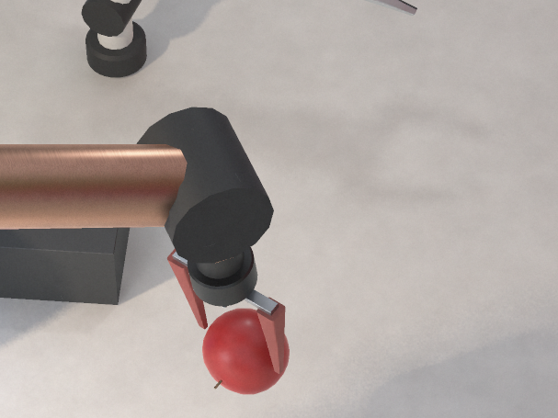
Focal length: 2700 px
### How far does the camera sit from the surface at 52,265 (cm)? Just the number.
280

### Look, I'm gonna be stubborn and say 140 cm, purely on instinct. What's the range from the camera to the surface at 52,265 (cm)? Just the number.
280

